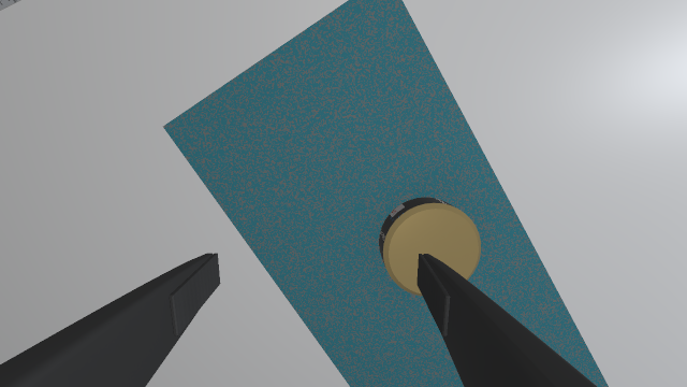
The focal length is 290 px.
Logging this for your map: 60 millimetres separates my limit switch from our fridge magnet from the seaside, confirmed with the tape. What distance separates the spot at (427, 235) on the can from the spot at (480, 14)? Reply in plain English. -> Straight-line distance, the spot at (427, 235) on the can to the spot at (480, 14): 194 millimetres.
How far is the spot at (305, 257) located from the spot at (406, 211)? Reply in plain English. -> Measured point to point, the spot at (305, 257) and the spot at (406, 211) are 108 millimetres apart.
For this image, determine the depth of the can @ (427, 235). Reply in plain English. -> Measured from the camera, the can @ (427, 235) is 246 millimetres away.
